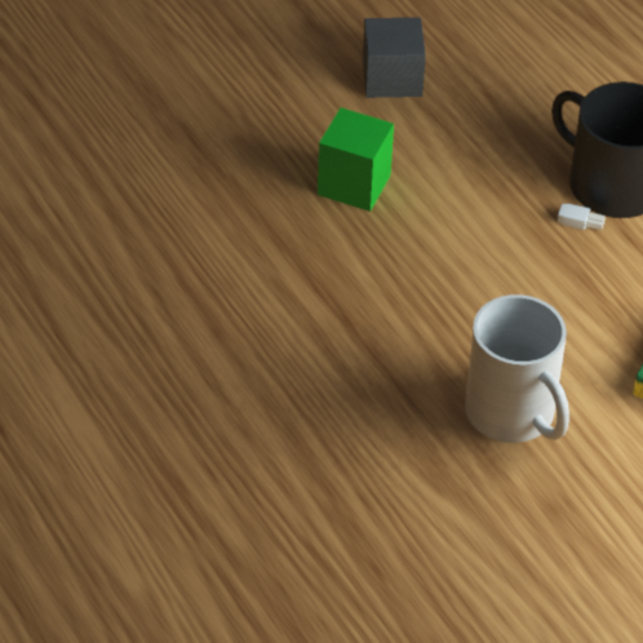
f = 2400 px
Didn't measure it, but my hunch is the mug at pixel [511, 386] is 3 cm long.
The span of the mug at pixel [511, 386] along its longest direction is 12 cm.
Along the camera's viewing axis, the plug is 217 cm out.
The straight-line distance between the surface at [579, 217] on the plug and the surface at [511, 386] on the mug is 27 cm.
